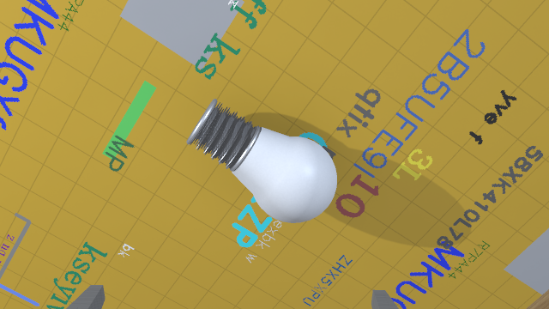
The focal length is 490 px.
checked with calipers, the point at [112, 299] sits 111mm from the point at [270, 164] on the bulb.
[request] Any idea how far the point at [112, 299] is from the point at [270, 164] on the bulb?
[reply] 111mm.
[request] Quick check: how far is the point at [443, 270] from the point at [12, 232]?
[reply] 183mm.
